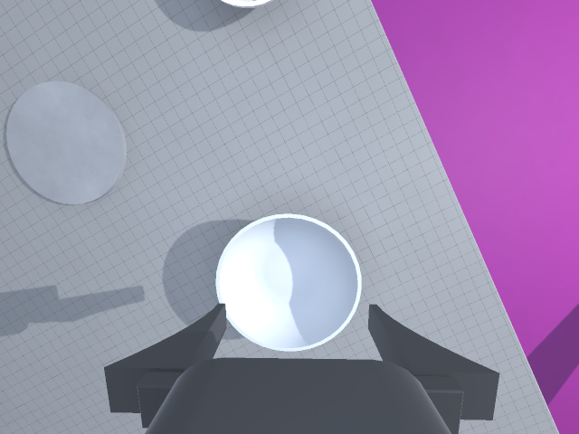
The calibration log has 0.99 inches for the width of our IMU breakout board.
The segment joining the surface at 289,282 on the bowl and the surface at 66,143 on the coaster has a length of 9 inches.
